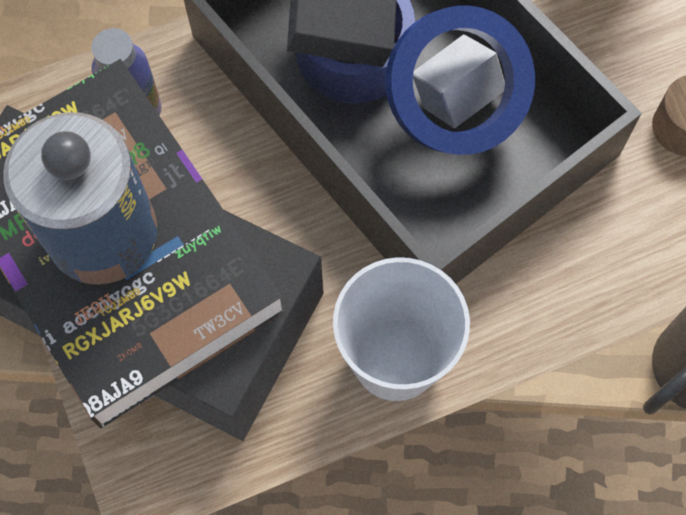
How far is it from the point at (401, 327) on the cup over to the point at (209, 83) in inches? The 3D distance between the point at (401, 327) on the cup and the point at (209, 83) comes to 10.1 inches.
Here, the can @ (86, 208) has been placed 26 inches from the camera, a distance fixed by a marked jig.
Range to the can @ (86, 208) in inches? The can @ (86, 208) is at a depth of 26 inches.
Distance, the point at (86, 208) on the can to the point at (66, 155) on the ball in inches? Measured in 3D, the distance from the point at (86, 208) on the can to the point at (66, 155) on the ball is 1.3 inches.
